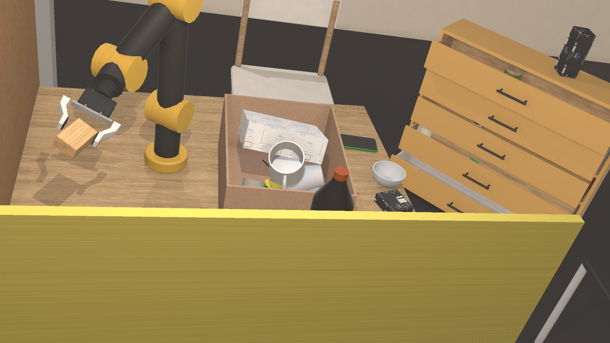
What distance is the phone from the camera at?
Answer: About 1.98m.
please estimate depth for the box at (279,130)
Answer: About 1.59m.
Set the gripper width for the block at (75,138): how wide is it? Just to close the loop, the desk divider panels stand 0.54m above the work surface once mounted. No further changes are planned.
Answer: About 0.08m.
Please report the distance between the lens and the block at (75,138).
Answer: About 1.29m.
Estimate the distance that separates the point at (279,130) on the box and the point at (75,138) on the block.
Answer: About 0.5m.
